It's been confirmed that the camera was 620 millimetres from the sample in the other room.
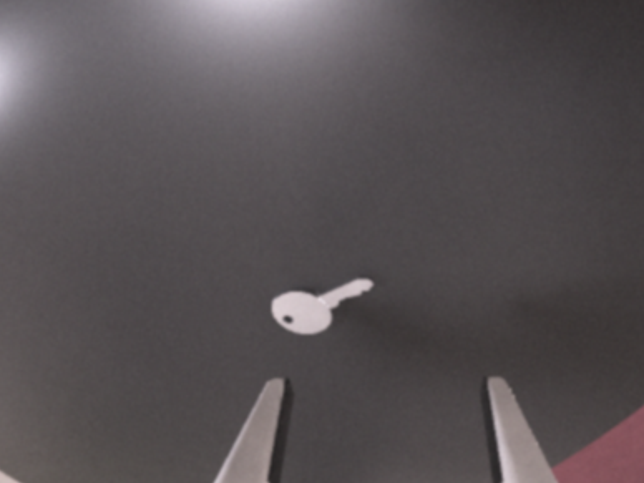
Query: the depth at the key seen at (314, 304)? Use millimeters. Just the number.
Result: 151
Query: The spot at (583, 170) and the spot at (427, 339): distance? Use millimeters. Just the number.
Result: 80
